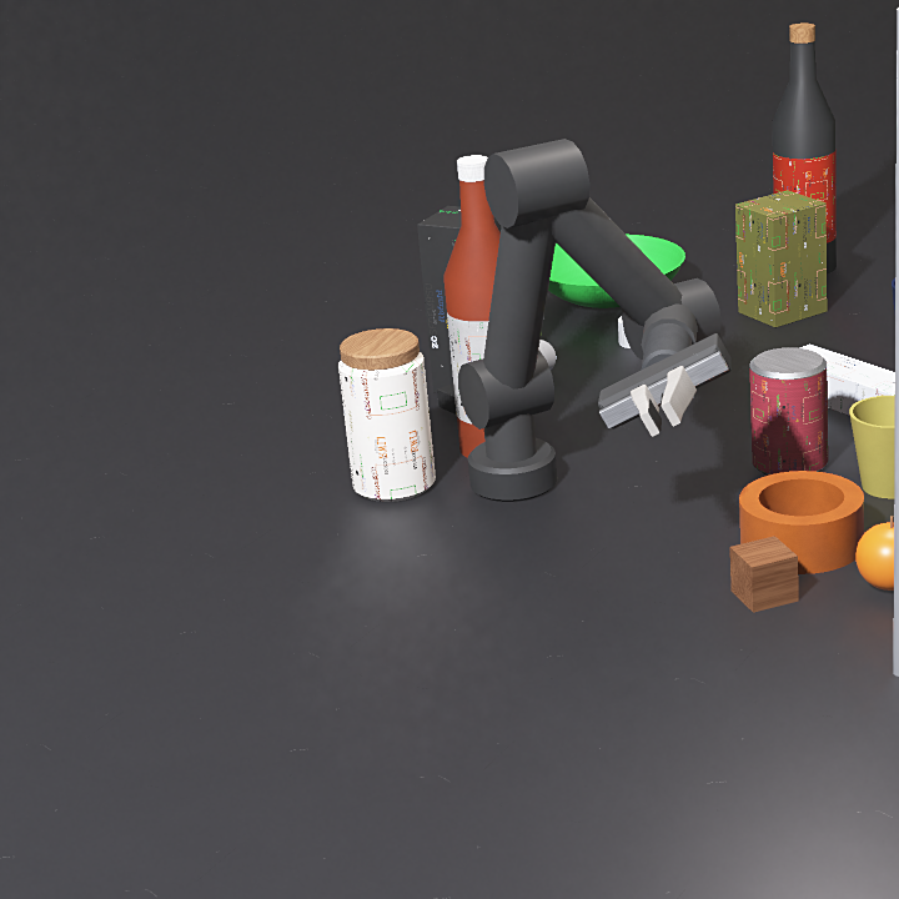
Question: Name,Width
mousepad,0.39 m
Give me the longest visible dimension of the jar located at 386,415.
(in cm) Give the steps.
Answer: Depth ≈ 189.7 cm
Edges: (377, 330), (395, 501)
Apparent size = sqrt((395 - 377)^2 + (501 - 330)^2) = 172 px
Focal length ≈ 1980 px
Real size = depth * apparent size / focal length = 189.7 * 172 / 1980 = 16.5 cm
